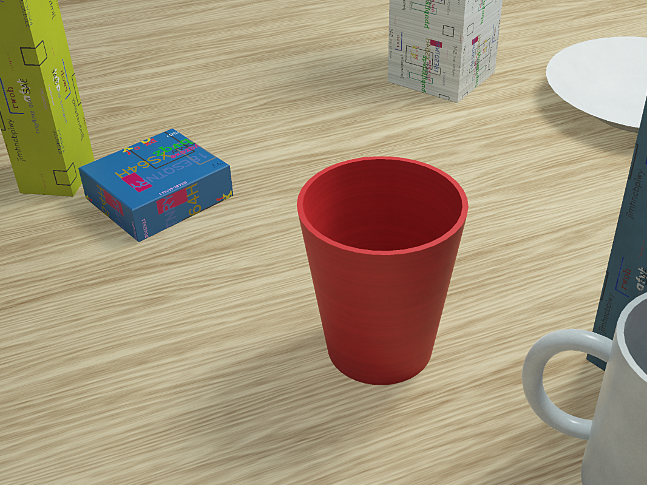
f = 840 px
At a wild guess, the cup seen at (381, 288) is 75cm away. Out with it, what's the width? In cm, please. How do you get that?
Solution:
Distance ≈ 42.6 cm
Opposite edges: (306, 250), (448, 286)
Size in pixels = √((448 - 306)² + (286 - 250)²) = 146 px
Physical size = distance × size in pixels / focal length = 42.6 × 146 / 840 = 7.4 cm
